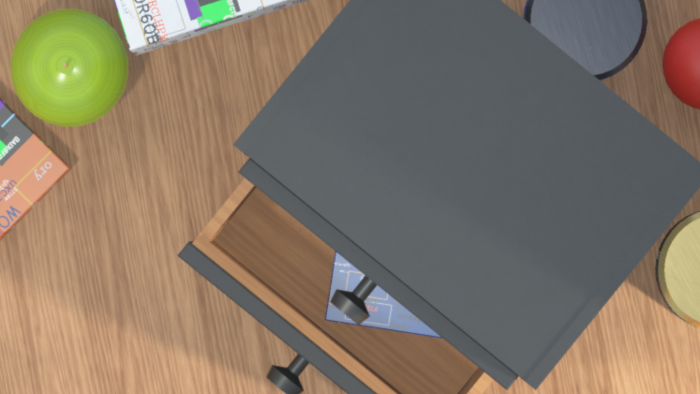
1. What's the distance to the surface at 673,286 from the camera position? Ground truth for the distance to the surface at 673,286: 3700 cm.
Roughly 282 cm. The 3700 cm figure must have the wrong number or unit.
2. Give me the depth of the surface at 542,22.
282 cm
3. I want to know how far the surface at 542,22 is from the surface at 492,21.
26 cm
